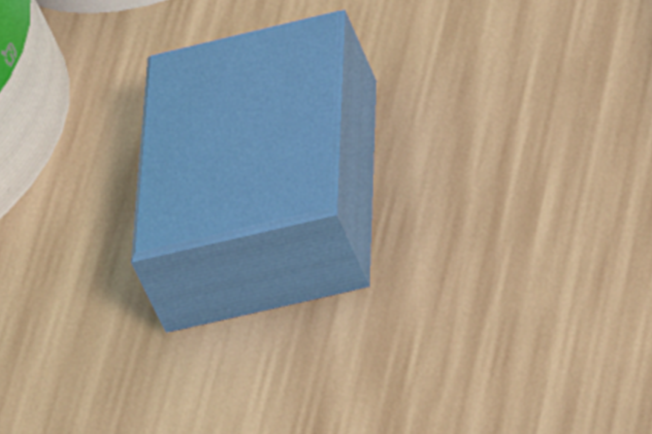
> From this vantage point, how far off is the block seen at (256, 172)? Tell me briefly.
That's 698 mm.
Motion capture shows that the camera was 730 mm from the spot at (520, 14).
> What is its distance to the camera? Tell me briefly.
730 mm.
